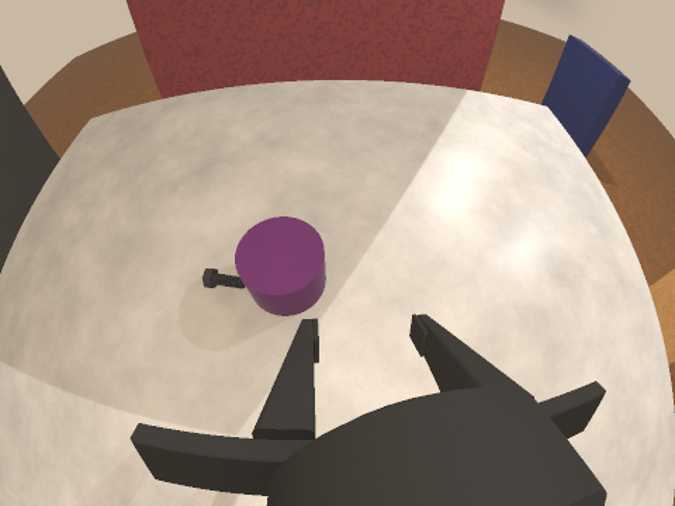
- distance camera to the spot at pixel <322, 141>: 0.267 m.
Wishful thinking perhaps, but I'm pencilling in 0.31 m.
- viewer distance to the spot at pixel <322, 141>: 0.267 m.
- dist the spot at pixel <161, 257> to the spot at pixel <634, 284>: 0.425 m.
